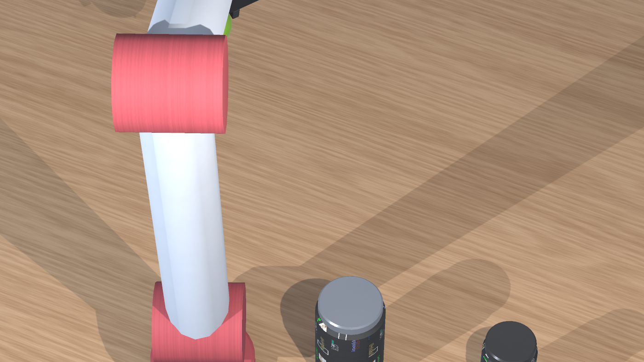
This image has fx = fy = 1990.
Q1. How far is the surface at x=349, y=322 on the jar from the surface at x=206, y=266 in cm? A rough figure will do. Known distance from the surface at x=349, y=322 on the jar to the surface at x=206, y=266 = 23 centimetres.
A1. 23 centimetres

